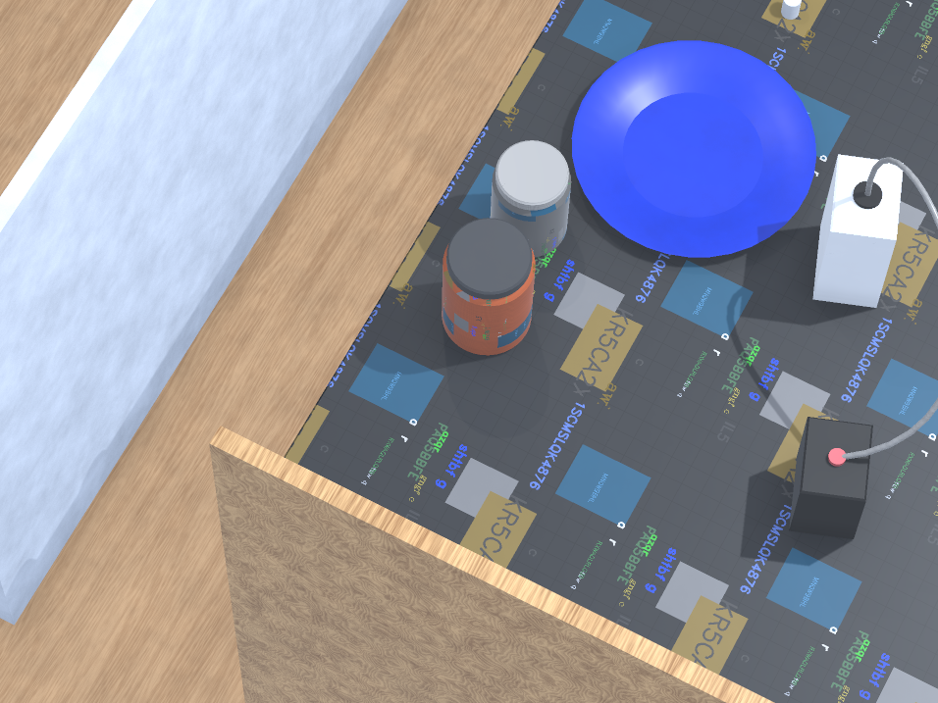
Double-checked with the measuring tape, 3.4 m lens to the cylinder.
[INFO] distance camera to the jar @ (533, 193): 3.2 m
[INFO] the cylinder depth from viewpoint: 3.4 m
